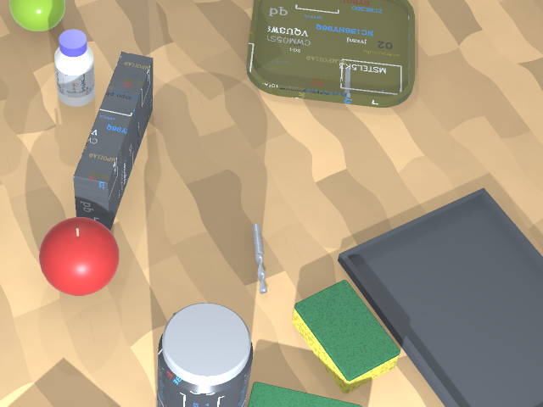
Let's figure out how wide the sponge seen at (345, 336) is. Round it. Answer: approximately 0.07 m
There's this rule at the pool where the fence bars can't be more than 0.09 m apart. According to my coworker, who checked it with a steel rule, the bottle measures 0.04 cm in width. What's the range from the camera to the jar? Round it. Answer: approximately 0.98 m
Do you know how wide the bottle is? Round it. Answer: Roughly 0.04 m. The 0.04 cm figure must have the wrong number or unit.
